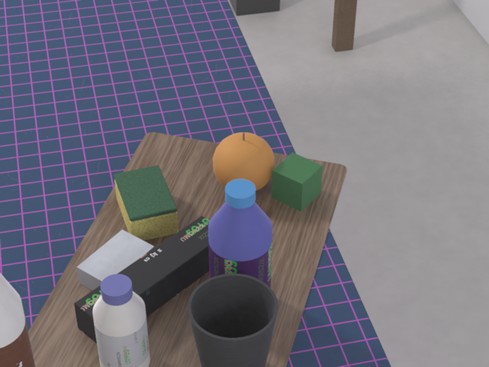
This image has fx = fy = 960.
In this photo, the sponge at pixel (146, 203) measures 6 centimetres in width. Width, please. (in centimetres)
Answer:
6
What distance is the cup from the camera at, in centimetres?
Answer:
91
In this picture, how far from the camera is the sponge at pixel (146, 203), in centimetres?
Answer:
104
